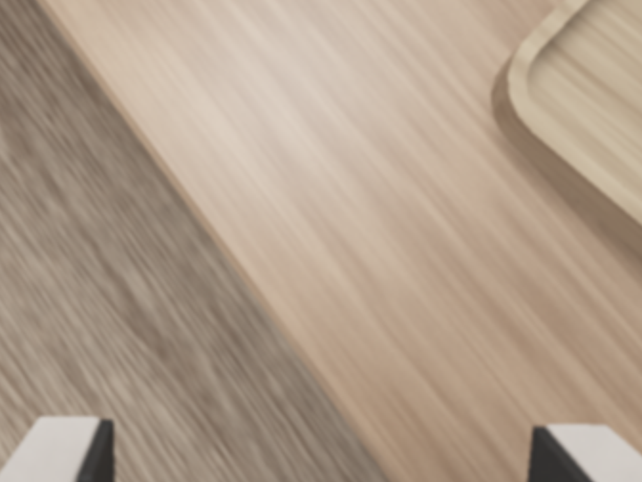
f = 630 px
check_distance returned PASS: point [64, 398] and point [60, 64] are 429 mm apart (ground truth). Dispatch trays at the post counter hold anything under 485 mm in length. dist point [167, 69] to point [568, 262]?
93 mm
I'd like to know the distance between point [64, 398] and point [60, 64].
429 mm
